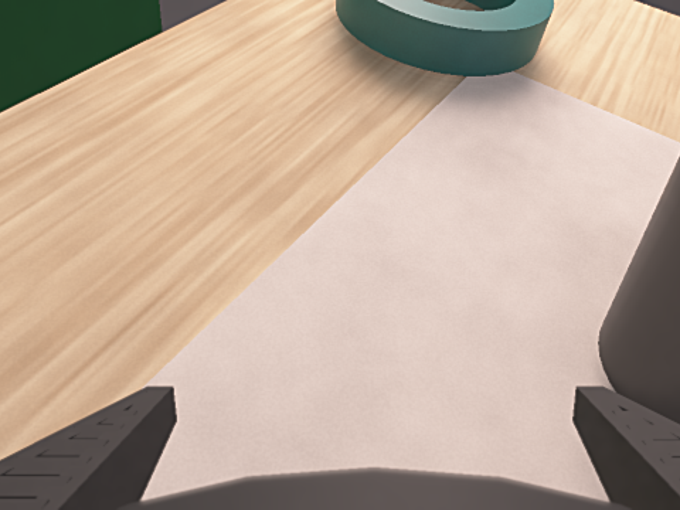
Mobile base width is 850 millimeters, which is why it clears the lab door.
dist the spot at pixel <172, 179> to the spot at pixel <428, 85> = 133 millimeters
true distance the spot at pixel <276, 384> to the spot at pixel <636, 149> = 202 millimeters
